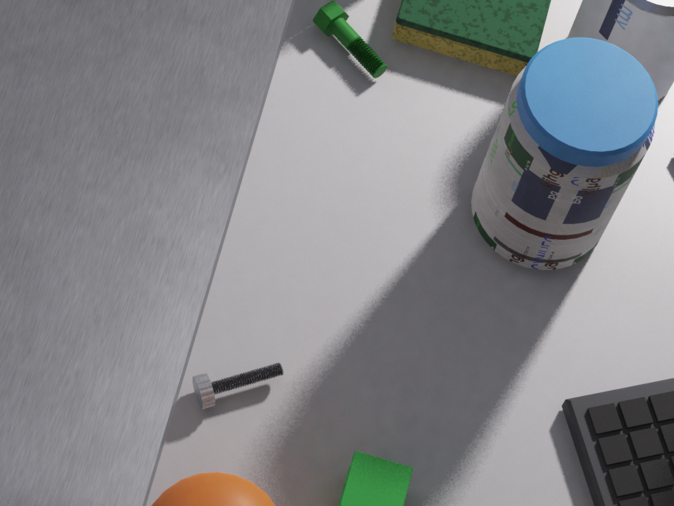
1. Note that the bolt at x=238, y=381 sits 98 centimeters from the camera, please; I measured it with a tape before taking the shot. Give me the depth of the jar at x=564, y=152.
93 centimeters
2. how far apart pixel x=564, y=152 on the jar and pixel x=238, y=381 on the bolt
22 centimeters
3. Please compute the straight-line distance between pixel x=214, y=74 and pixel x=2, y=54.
22 centimeters
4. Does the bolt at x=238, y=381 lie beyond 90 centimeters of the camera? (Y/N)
Y
